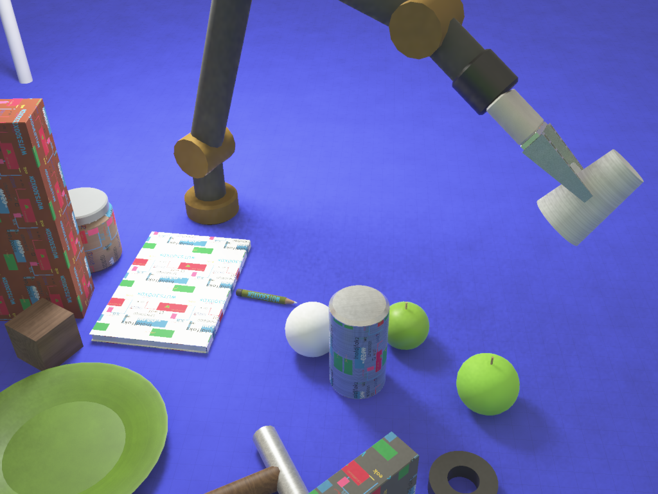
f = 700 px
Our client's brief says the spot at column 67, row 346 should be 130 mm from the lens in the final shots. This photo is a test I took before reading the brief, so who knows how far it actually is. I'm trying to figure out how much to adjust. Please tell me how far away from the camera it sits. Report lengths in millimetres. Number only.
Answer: 848
